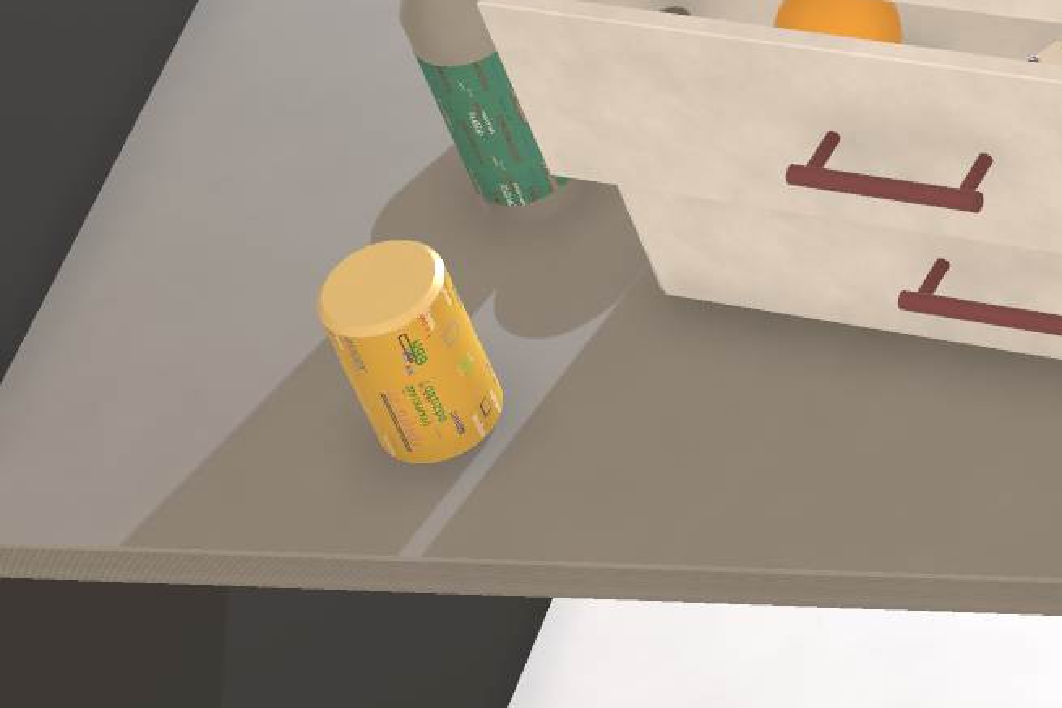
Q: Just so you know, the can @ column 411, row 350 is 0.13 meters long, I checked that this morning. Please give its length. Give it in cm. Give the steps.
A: Real size = 13.0 cm (from the question)
No estimate is needed, so the answer is 13.0 cm.
